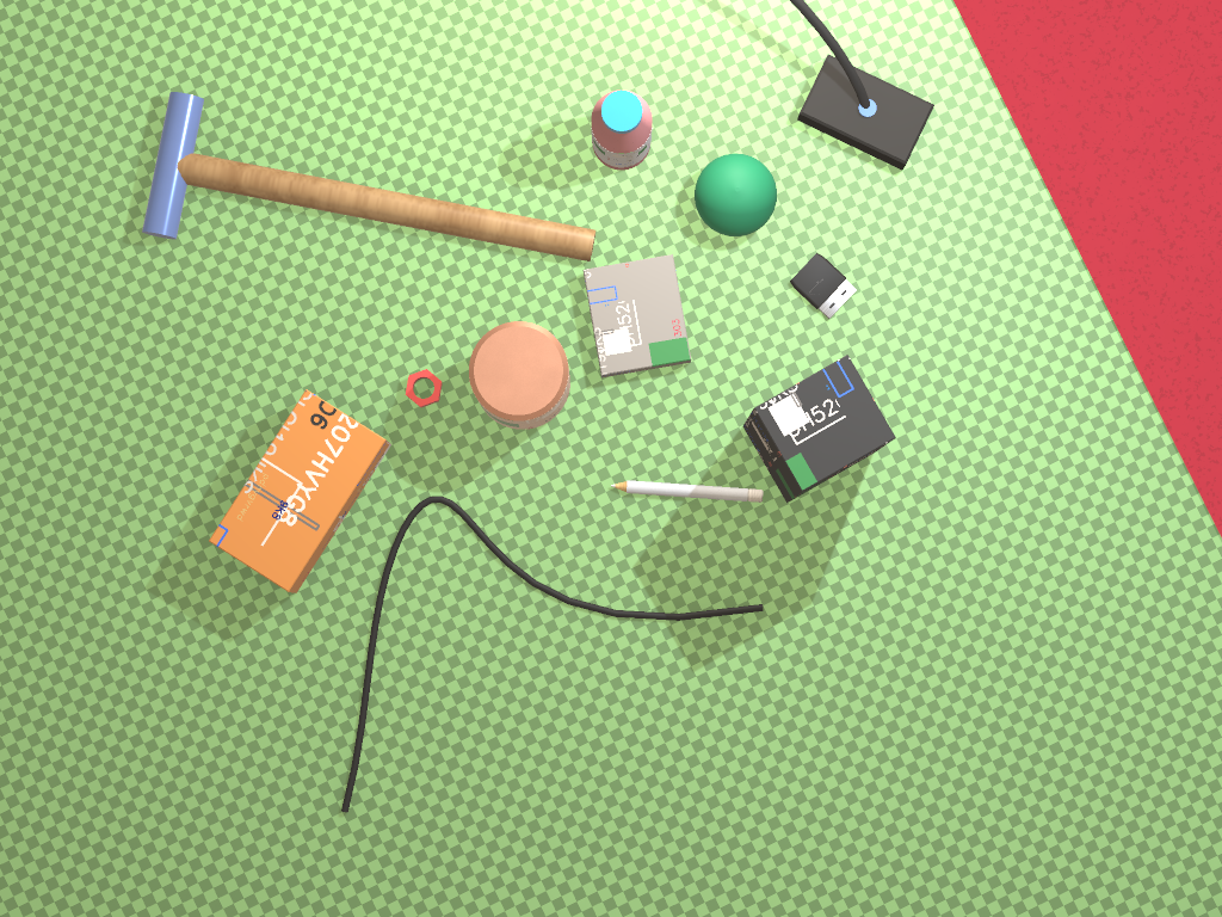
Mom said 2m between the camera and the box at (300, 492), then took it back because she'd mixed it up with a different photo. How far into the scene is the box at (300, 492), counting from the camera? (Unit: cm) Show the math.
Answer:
Real size ≈ 13.4 cm
Edge pixels: (252, 567), (348, 416)
Size in pixels = sqrt((348 - 252)^2 + (567 - 416)^2) = 179 px
Focal length ≈ 3270 px
Distance from the camera = focal length * real size / size in pixels = 3270 * 13.4 / 179 = 244.8 cm
